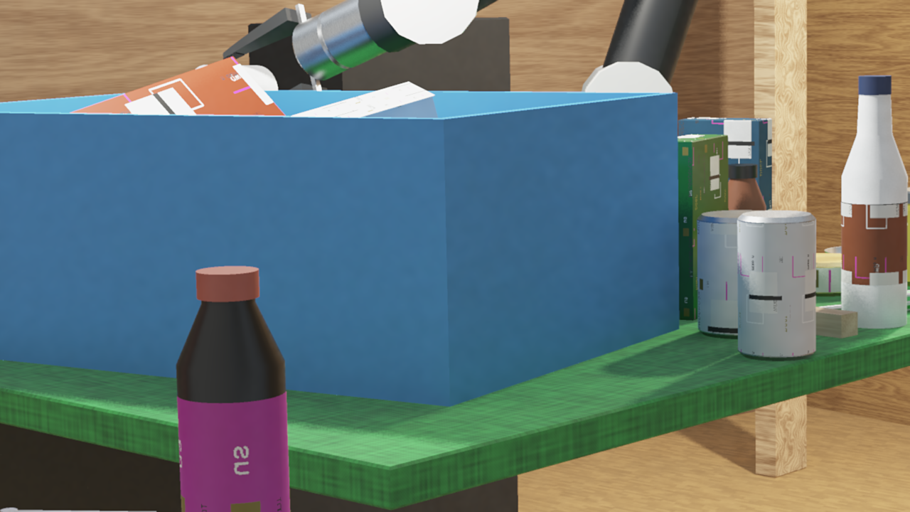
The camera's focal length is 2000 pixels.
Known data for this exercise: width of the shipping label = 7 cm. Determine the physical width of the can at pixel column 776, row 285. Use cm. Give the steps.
Distance ~ 169.8 cm
Opposite edges: (738, 285), (815, 285)
Apparent size = 815 - 738 = 77 px
Actual size = distance * apparent size / focal length = 169.8 * 77 / 2000 = 6.5 cm
